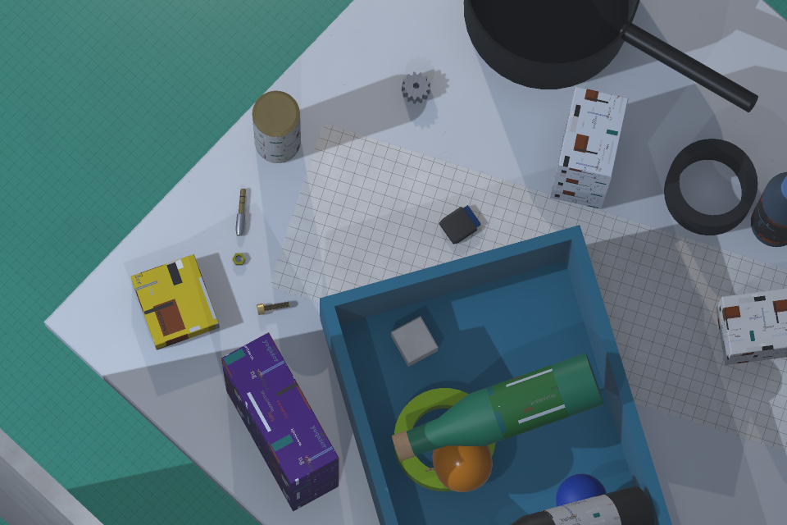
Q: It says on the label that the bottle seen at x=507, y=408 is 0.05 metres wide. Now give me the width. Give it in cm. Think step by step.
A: True size = 5.0 cm, as given
Answer: 5.0 cm
